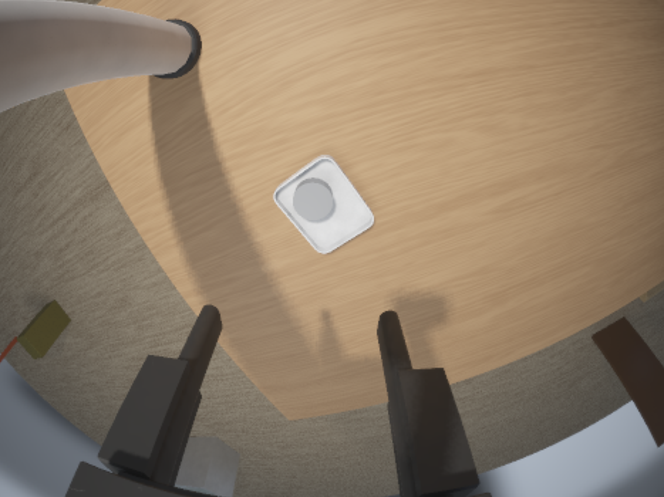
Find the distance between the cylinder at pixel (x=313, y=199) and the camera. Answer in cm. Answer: 43.4 cm
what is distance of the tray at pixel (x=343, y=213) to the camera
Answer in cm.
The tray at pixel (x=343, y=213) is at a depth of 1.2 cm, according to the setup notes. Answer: I think there's been a mix-up: it looks like 47.2 cm, not 1.2 cm.
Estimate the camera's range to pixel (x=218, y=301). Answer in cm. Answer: 56.2 cm
